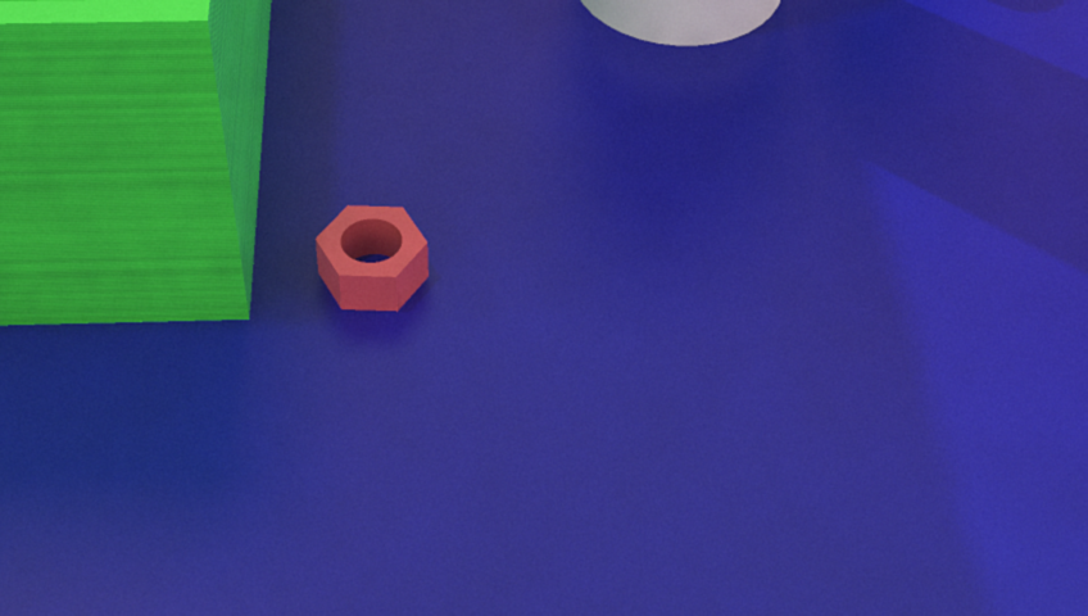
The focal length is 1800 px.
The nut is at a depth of 37 cm.
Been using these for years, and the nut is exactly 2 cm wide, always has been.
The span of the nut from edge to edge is 2 cm.
